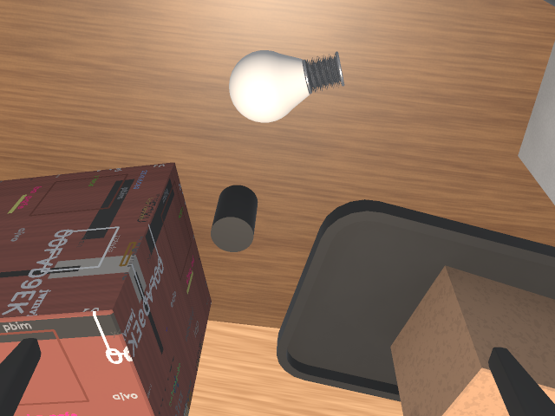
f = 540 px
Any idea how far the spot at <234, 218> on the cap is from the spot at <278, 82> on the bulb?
6.3 centimeters
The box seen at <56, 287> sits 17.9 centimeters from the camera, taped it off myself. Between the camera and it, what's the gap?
17.9 centimeters
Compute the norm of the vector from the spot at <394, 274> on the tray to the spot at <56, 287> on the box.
16.5 centimeters
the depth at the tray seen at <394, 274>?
27.6 centimeters
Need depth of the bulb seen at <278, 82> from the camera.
20.1 centimeters
